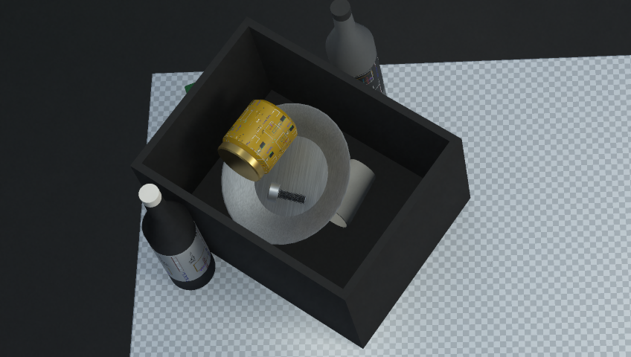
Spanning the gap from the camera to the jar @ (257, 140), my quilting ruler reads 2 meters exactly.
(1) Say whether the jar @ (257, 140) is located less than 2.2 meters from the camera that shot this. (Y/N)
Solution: Y
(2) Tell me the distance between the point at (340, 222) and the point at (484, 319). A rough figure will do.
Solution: about 0.2 meters
